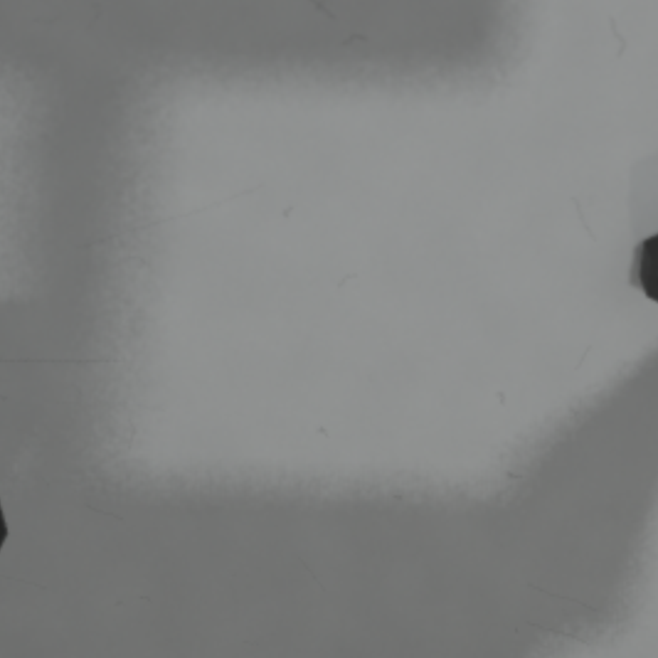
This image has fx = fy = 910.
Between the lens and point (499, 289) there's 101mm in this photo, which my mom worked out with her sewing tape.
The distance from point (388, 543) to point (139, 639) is 43mm.
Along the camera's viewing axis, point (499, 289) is 101mm out.
